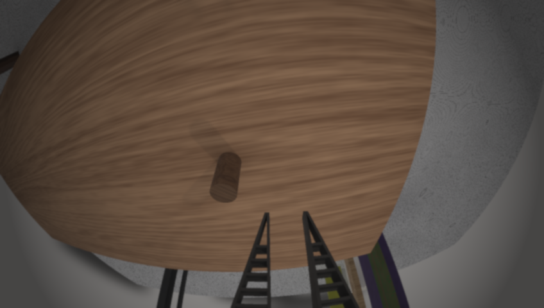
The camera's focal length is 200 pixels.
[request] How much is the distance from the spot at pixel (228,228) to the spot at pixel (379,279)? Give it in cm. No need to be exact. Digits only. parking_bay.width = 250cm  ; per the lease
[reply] 137
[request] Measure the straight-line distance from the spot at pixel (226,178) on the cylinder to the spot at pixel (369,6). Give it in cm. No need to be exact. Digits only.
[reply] 22
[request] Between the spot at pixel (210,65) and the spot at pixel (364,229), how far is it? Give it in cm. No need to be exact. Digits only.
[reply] 39
